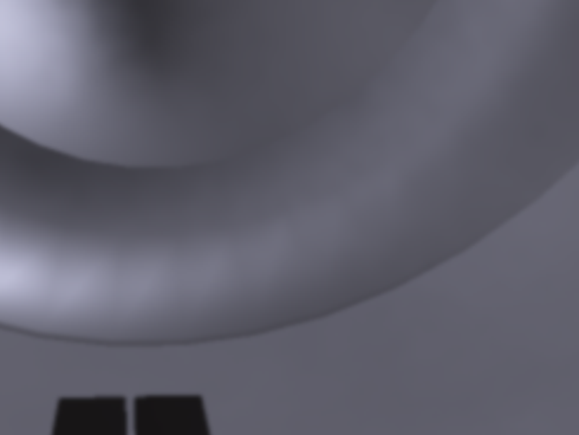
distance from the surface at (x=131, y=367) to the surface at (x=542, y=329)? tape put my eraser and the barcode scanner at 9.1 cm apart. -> 14.6 cm
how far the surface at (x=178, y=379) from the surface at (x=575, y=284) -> 13.8 cm
